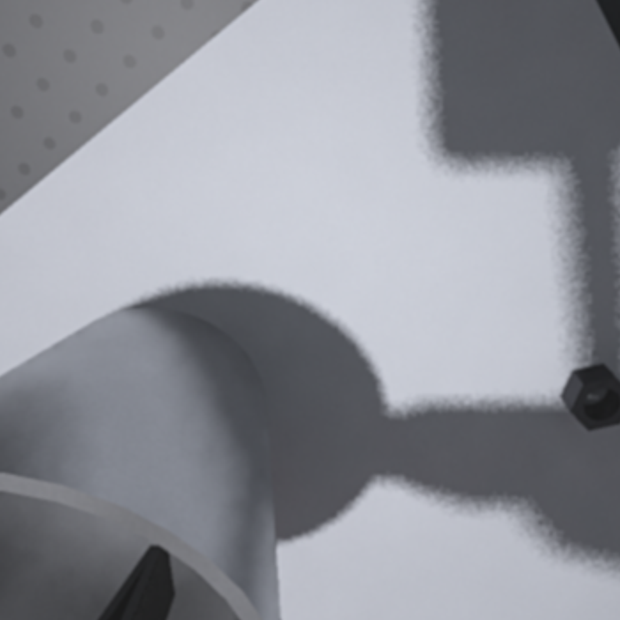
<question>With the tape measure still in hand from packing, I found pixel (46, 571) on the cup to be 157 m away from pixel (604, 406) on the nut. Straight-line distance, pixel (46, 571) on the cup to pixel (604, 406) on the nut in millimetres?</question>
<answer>157 m can't be right. It looks like about 157 mm.</answer>
